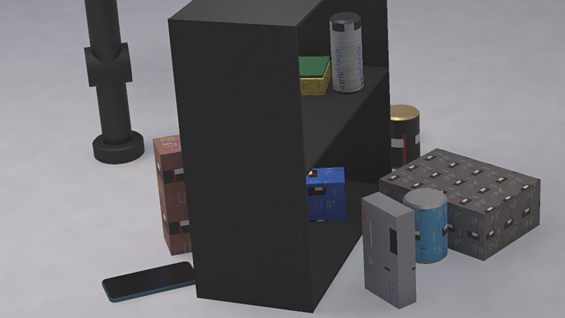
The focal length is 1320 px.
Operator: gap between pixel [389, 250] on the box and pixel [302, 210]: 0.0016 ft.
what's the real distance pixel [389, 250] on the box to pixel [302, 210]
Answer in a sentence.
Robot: Roughly 0.5 ft. The 0.0016 ft figure must have the wrong number or unit.
